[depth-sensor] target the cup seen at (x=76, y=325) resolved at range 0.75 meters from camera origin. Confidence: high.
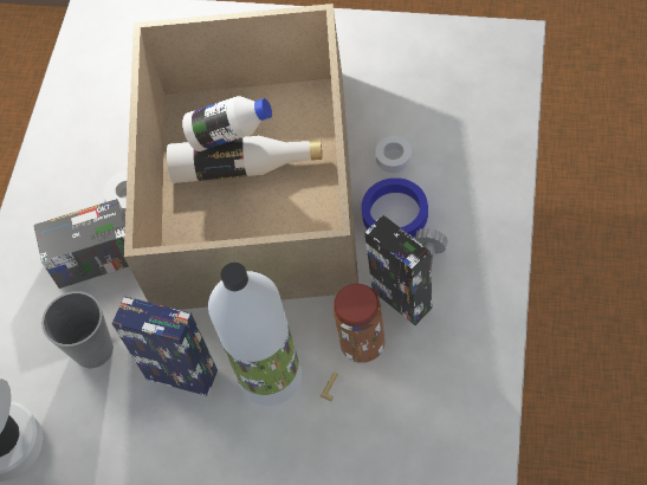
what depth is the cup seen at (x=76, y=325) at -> 0.75 meters
